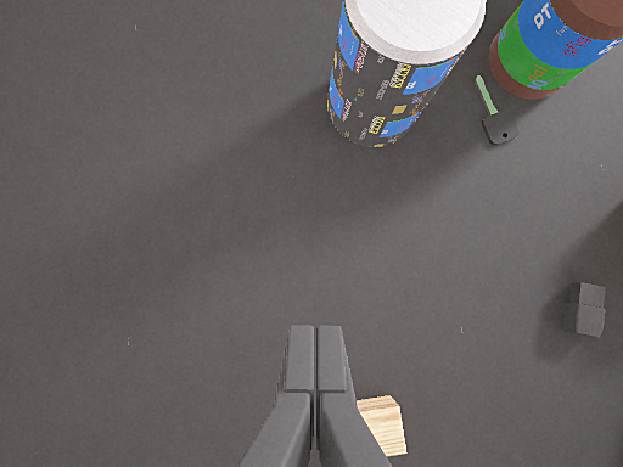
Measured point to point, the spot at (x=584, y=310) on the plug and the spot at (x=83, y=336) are 33.4 centimetres apart.
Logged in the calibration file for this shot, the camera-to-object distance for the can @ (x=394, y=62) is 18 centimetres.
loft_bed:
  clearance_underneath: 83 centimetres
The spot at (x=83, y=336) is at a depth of 26.3 centimetres.
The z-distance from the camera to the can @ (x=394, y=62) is 18 centimetres.
